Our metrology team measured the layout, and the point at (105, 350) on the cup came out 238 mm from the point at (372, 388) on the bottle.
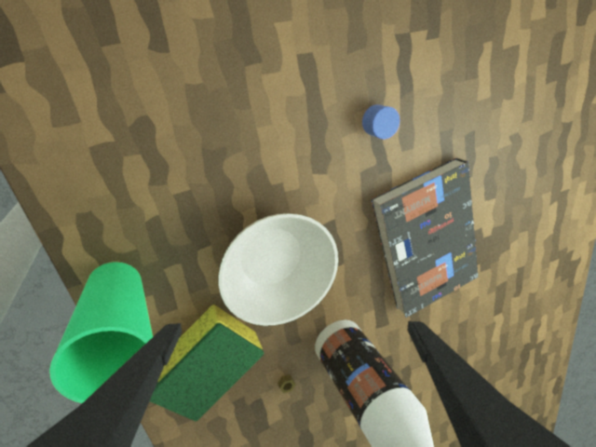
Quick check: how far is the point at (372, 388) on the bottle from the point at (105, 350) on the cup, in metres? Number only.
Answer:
0.238
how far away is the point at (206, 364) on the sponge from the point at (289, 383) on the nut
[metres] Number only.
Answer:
0.137
